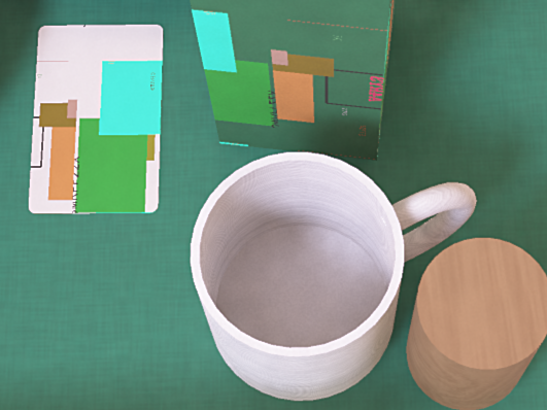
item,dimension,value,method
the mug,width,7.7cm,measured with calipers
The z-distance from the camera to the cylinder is 49.7cm.
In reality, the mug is 7.7cm wide.
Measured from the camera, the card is 60.2cm away.
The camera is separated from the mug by 57.9cm.
